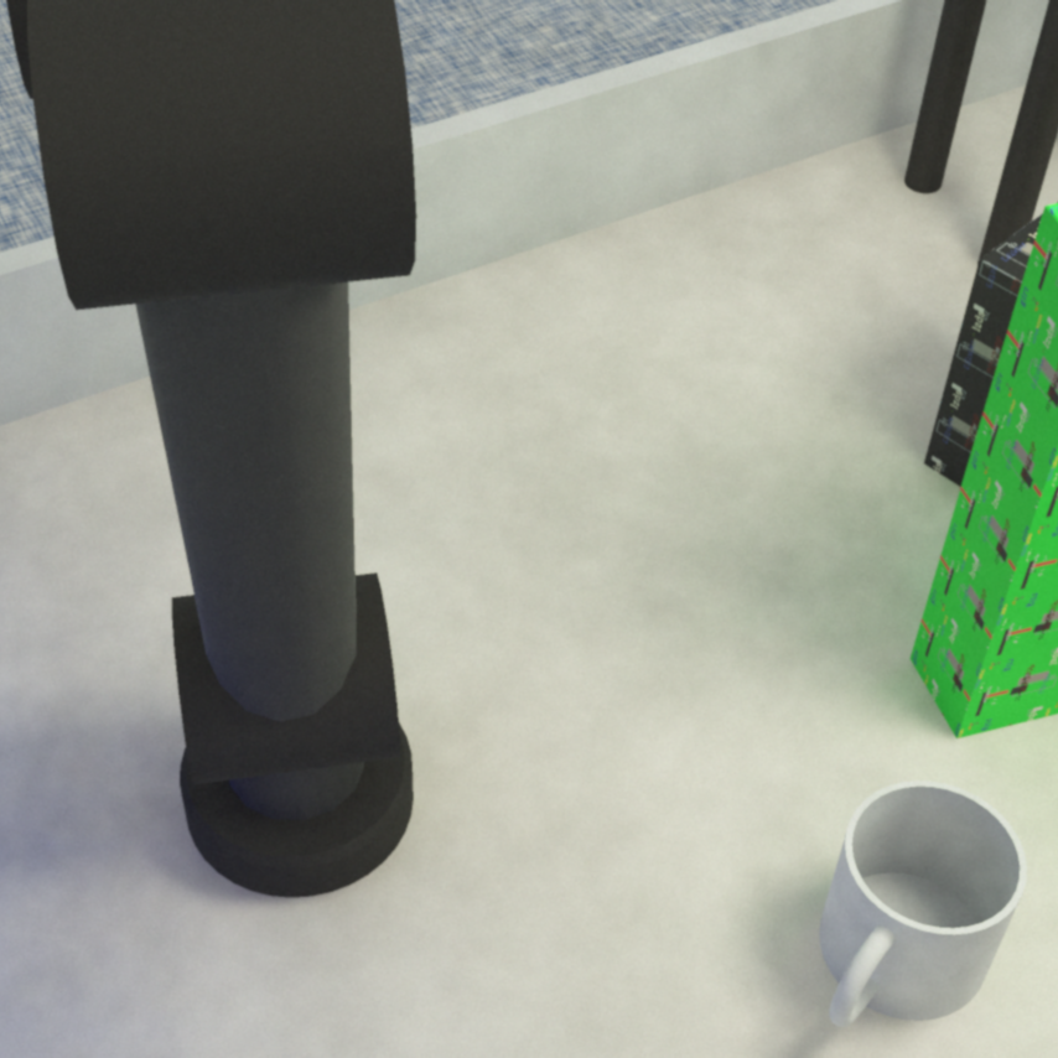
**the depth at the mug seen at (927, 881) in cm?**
It's roughly 88.8 centimetres from the lens.

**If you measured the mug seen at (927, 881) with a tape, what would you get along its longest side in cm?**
My estimate is 11.1 centimetres.

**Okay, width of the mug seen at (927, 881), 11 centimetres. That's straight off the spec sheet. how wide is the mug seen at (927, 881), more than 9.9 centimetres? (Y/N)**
Y

